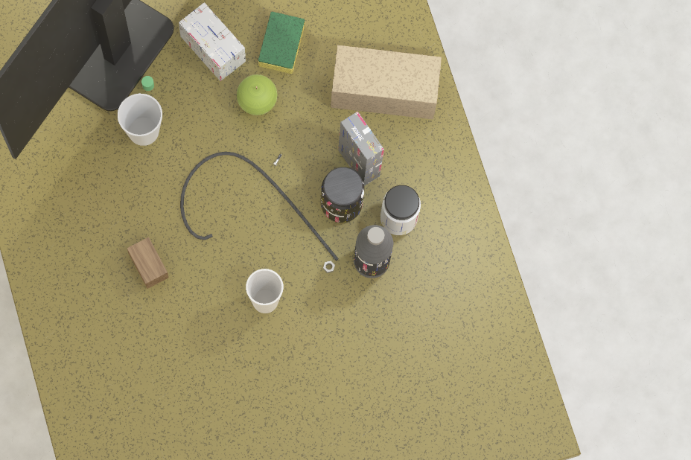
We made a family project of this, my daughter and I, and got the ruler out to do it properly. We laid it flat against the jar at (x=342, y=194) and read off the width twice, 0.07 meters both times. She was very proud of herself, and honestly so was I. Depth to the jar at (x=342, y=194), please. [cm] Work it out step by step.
Physical size ≈ 7.0 cm (as stated)
Edges: (321, 193), (362, 195)
Size in the image = sqrt((362 - 321)^2 + (195 - 193)^2) = 41 px
Focal length ≈ 2010 px
Depth = focal length * physical size / size in the image = 2010 * 7.0 / 41 = 343.2 cm
